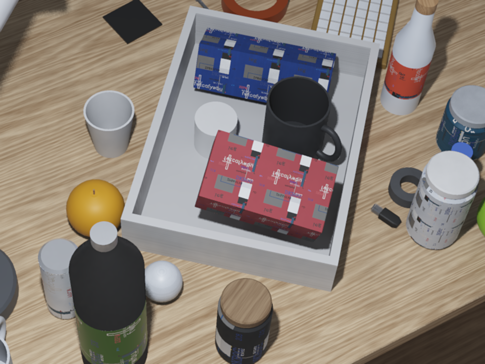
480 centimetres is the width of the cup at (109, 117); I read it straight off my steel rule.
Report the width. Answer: I think there's been a mix-up: it looks like 7 centimetres, not 480 centimetres.
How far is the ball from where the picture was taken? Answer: 149 centimetres.
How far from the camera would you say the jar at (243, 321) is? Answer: 138 centimetres.
